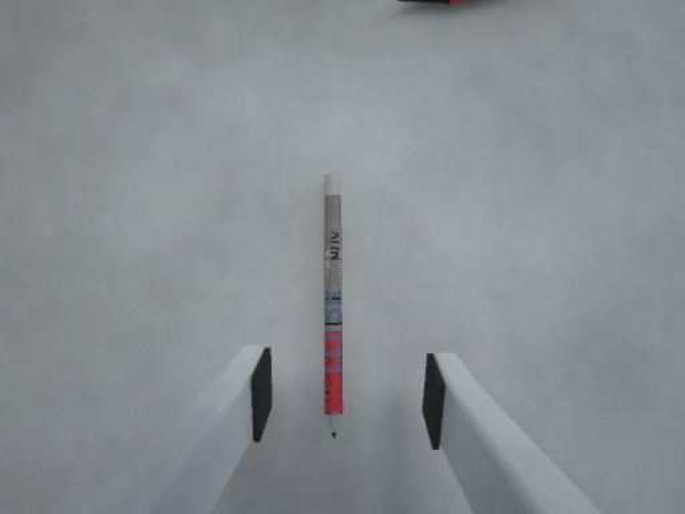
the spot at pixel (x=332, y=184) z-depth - 184 mm.
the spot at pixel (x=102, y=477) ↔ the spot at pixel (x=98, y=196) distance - 129 mm.
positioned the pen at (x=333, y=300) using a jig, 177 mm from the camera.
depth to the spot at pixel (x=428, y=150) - 198 mm.
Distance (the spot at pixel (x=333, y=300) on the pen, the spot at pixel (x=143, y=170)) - 114 mm.
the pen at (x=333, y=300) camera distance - 177 mm.
